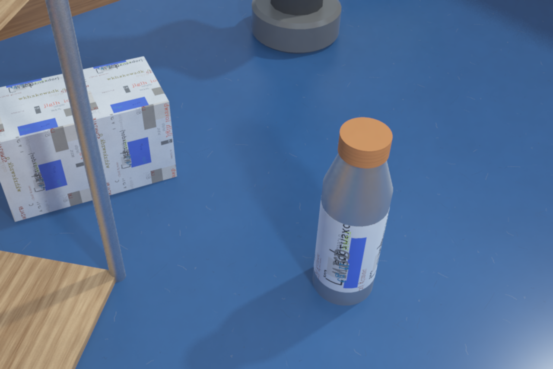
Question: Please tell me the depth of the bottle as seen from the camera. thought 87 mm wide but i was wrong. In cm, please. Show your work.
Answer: Actual size: about 4.1 cm
Opposite edges: (320, 207), (387, 215)
Size in the image = sqrt((387 - 320)^2 + (215 - 207)^2) = 67 px
Focal length: about 660 px
Depth = focal length * actual size / size in the image = 660 * 4.1 / 67 = 40.4 cm
